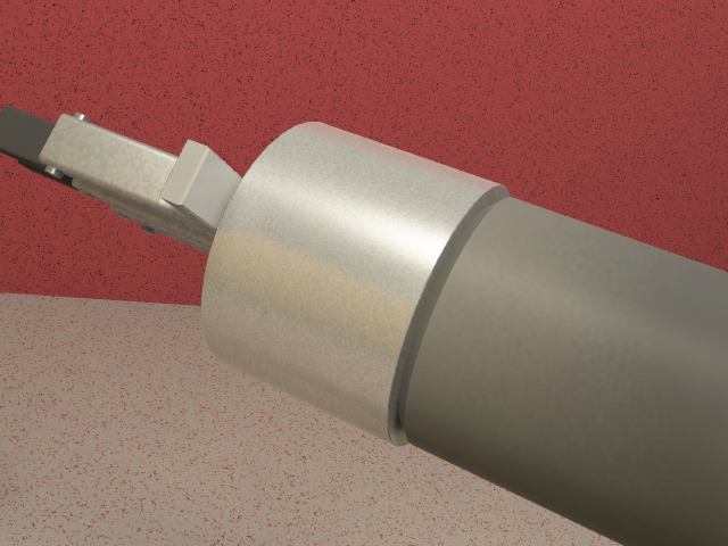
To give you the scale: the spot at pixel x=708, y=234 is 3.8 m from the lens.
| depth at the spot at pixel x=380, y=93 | 3.063 m. |
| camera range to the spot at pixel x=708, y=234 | 3.8 m. |
